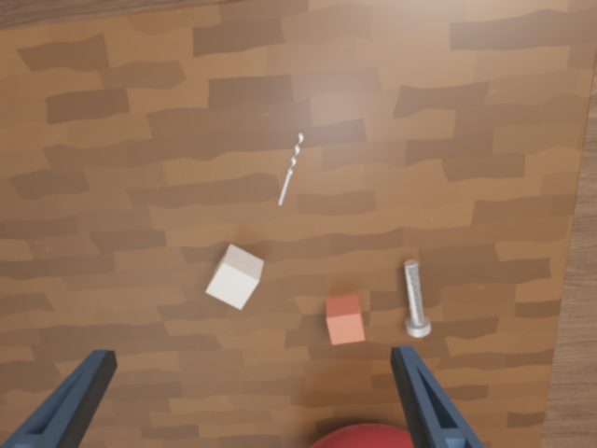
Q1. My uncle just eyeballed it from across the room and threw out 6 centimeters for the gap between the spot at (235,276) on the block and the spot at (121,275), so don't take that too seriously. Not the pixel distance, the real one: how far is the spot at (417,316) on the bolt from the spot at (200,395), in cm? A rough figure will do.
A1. 25

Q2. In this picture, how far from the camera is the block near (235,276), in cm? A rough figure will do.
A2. 41

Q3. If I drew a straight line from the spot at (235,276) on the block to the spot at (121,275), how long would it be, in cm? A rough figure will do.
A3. 13

